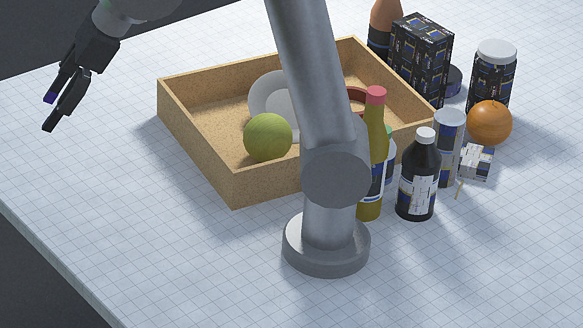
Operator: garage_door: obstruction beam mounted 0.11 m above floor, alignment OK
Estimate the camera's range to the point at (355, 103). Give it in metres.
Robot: about 2.26 m
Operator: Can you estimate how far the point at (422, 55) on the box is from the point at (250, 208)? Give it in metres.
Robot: about 0.43 m
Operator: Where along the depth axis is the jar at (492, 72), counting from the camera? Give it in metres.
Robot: about 2.16 m
